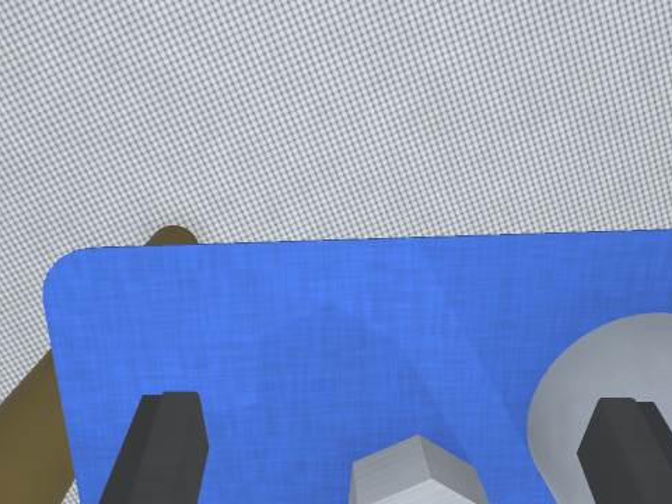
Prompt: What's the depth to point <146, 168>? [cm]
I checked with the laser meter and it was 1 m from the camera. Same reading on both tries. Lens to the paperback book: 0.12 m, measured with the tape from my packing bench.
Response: 100 centimeters

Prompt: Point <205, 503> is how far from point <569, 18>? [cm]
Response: About 99.8 centimeters

